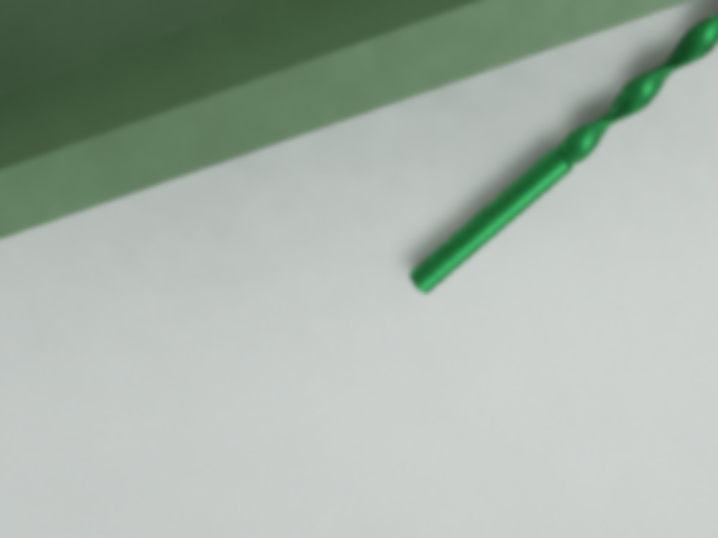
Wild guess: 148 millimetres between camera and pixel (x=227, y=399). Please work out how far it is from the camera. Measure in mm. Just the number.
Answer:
181
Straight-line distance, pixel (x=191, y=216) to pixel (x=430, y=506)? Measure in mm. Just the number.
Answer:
59
